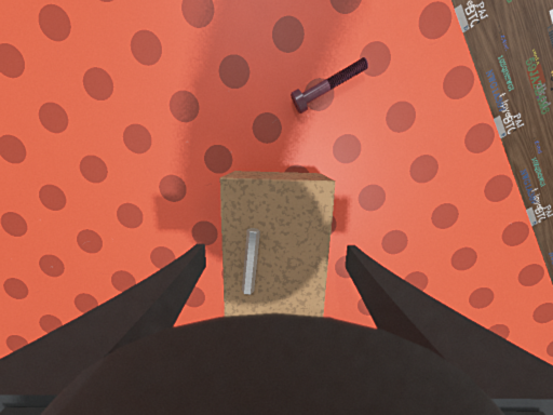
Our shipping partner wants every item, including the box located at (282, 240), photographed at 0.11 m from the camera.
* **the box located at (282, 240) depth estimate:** 0.139 m.
